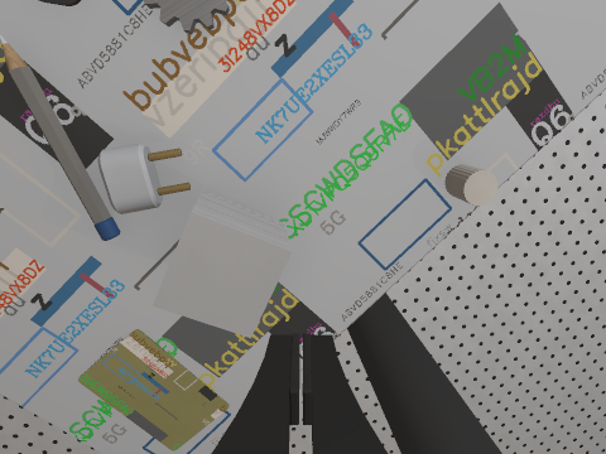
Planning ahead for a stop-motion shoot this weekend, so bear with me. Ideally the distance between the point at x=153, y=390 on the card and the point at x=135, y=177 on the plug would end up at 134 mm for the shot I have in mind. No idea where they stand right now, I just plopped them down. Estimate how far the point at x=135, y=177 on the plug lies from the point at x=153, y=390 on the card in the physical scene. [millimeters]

149 mm

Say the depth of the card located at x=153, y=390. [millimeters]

270 mm

